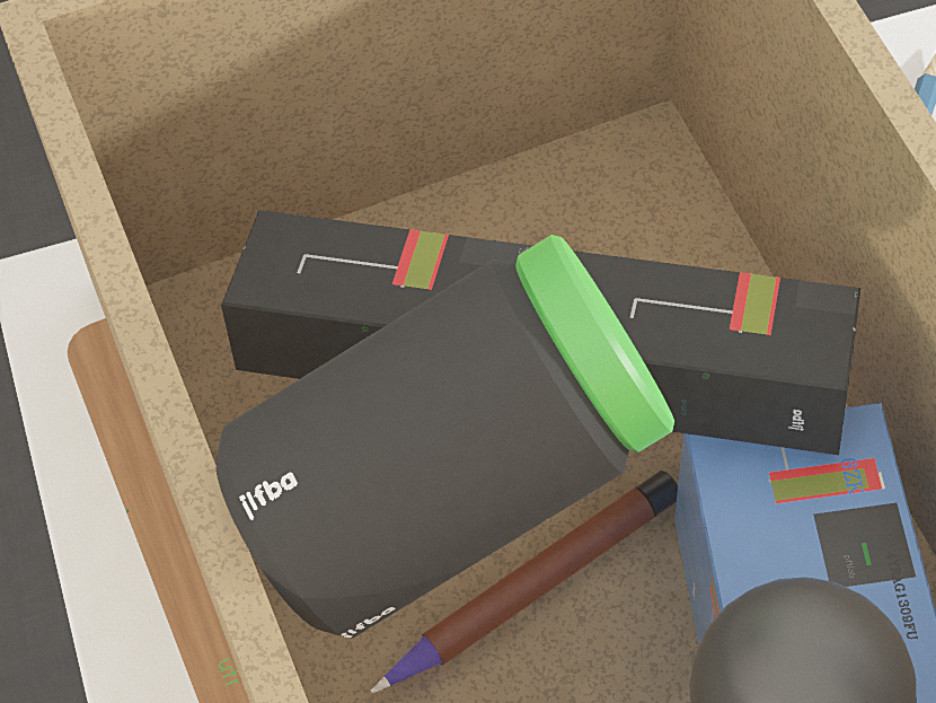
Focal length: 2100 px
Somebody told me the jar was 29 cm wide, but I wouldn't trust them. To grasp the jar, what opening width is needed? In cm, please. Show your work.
Distance ≈ 59.4 cm
Edges: (371, 334), (502, 546)
Size in the image = √((502 − 371)² + (546 − 334)²) = 249 px
True size = distance × size in the image / focal length = 59.4 × 249 / 2100 = 7.0 cm
